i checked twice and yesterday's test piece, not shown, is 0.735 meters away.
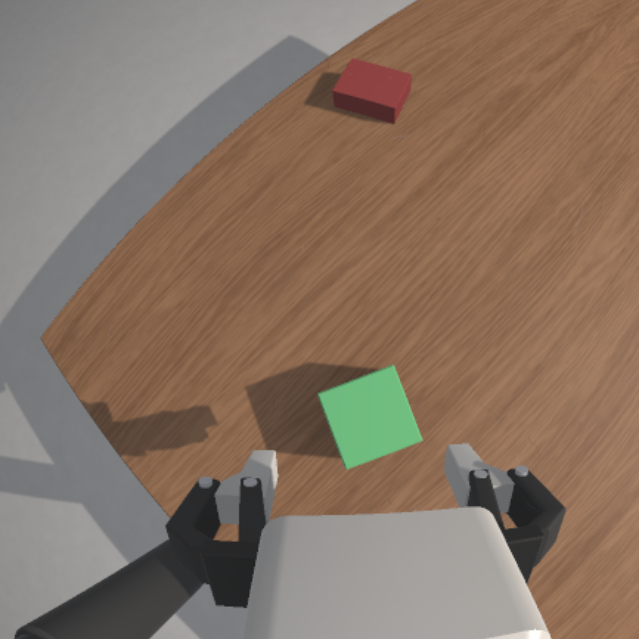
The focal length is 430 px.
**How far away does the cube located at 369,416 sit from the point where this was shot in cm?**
22.7 cm, roughly.

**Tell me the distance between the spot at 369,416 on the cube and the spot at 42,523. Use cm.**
Just about 143.7 cm.

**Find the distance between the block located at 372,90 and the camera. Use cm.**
Close to 29.5 cm.

